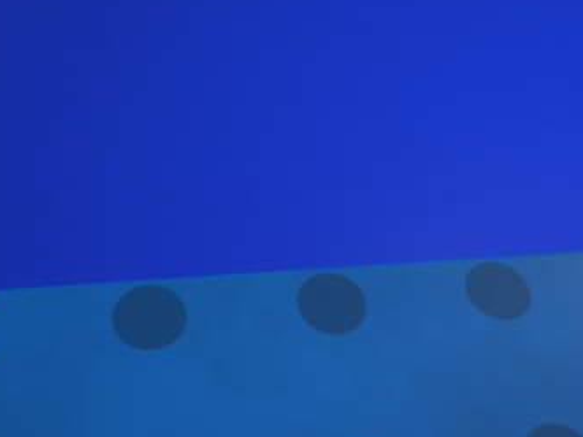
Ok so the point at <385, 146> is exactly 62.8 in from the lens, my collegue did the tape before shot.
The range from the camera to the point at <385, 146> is 62.8 in.
